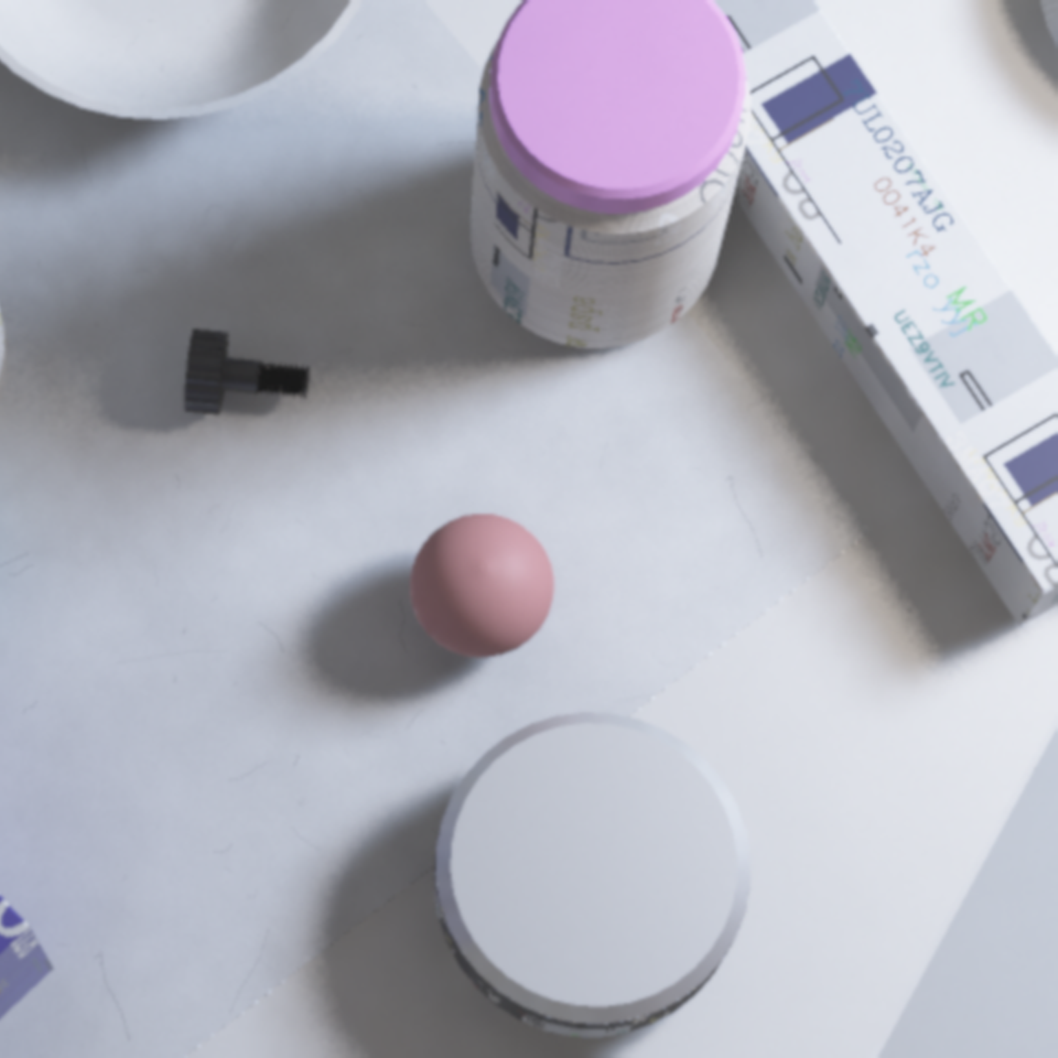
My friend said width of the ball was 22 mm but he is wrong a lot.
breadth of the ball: 39 mm
